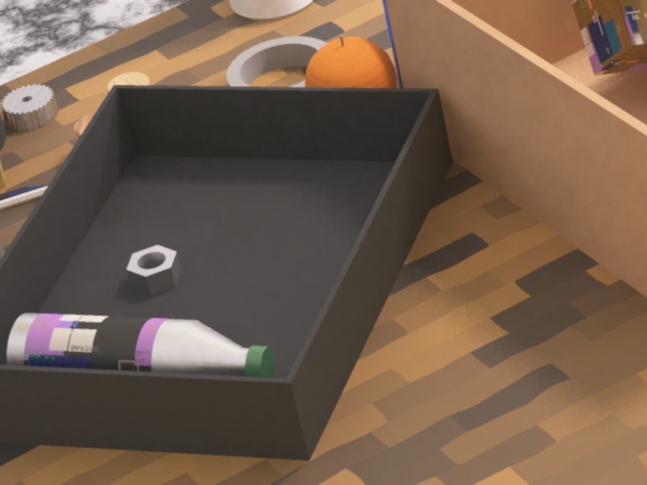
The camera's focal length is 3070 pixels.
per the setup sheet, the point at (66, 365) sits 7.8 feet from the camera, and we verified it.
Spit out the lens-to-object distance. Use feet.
7.8 feet
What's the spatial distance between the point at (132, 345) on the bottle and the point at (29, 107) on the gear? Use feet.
1.6 feet
